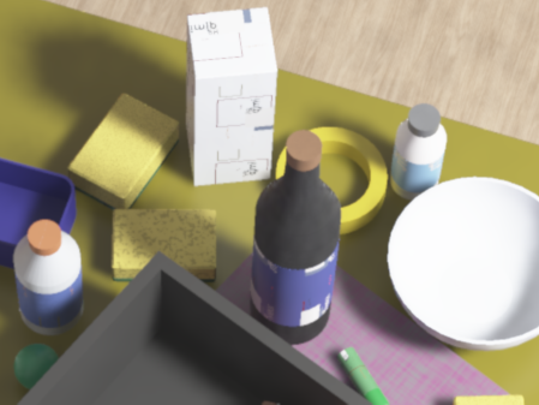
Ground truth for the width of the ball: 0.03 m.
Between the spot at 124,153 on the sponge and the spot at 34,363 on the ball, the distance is 0.17 m.
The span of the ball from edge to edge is 0.03 m.
